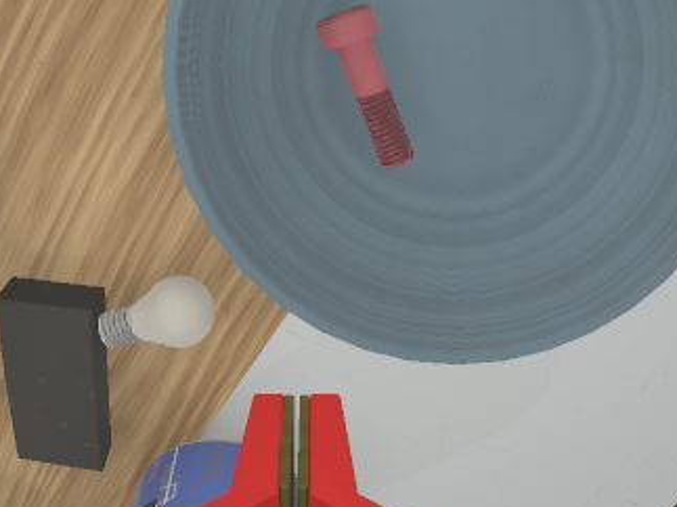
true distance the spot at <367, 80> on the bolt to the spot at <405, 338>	70 mm
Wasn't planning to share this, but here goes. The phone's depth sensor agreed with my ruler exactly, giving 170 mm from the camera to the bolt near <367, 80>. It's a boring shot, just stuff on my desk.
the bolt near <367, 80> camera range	170 mm
